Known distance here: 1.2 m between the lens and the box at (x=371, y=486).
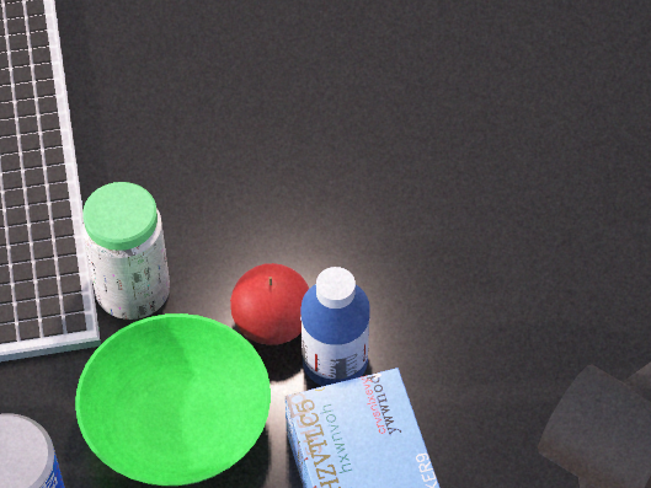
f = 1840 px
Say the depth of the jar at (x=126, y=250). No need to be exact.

1.3 m

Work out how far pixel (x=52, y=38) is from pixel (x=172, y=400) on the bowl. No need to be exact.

0.3 m

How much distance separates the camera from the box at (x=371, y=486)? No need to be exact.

1.2 m

